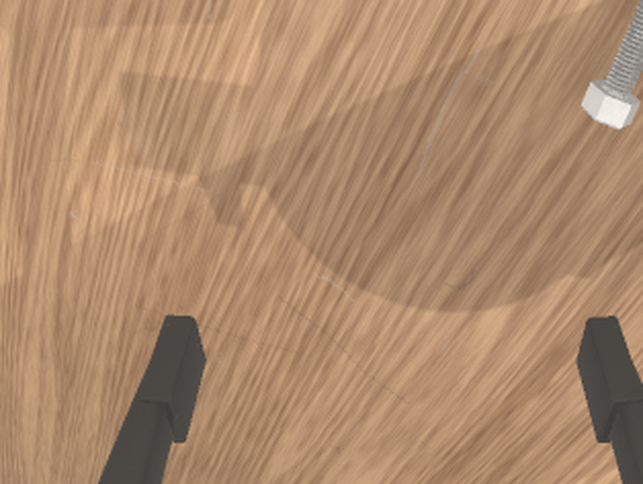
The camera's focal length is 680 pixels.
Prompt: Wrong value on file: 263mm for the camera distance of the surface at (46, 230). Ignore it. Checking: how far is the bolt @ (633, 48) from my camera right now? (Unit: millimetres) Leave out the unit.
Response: 110

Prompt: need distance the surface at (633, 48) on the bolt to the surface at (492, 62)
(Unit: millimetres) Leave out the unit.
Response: 28

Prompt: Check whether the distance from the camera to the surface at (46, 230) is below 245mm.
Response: Yes.

